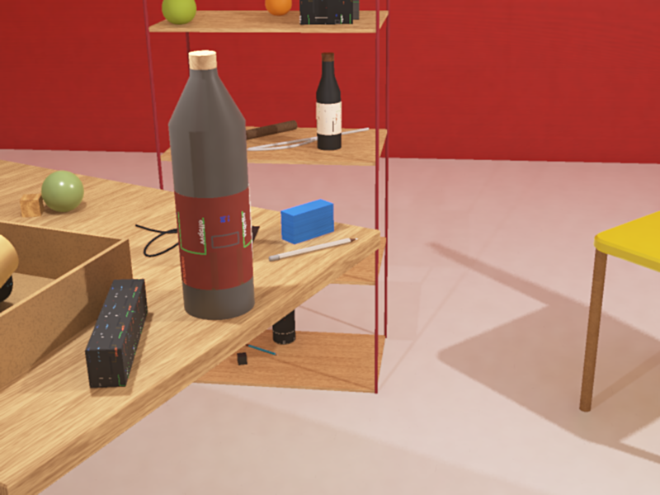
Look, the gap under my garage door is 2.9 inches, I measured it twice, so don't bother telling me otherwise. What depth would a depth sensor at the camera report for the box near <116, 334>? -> Estimated at 37.3 inches.
